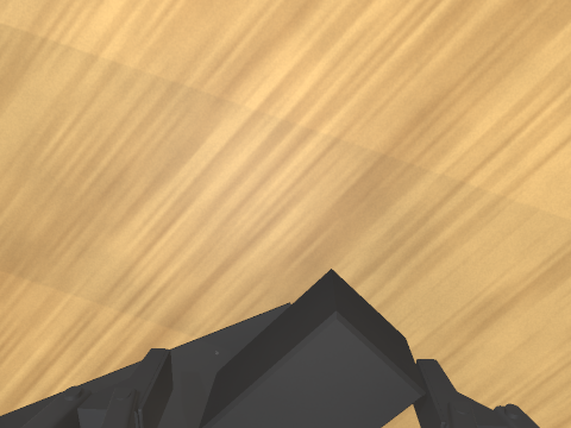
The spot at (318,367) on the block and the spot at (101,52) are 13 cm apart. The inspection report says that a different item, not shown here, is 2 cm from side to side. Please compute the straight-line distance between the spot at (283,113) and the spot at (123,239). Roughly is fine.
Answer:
8 cm
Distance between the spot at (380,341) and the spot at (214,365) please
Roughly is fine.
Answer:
8 cm
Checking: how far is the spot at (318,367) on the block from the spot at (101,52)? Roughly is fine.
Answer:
13 cm
